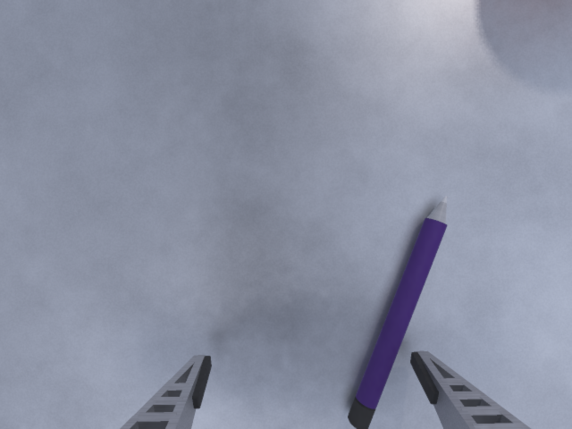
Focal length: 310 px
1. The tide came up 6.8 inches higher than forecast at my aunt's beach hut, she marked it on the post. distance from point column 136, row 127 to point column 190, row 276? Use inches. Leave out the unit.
3
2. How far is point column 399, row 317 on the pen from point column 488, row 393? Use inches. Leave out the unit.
2.3
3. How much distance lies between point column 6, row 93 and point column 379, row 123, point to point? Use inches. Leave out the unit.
7
